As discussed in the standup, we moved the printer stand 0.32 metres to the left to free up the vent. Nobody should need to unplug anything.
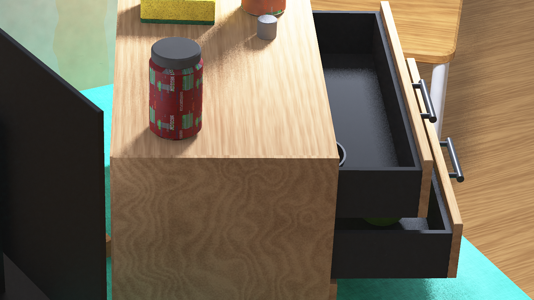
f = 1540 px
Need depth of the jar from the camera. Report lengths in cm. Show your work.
Physical span ≈ 6.7 cm
Edge pixels: (148, 88), (202, 88)
Span in the image = 202 − 148 = 54 px
Depth = focal length × physical span / span in the image = 1540 × 6.7 / 54 = 191.1 cm
